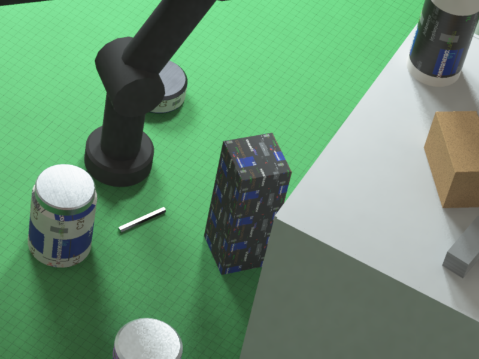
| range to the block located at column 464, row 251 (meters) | 1.8 |
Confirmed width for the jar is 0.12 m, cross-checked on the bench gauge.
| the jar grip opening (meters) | 0.12 |
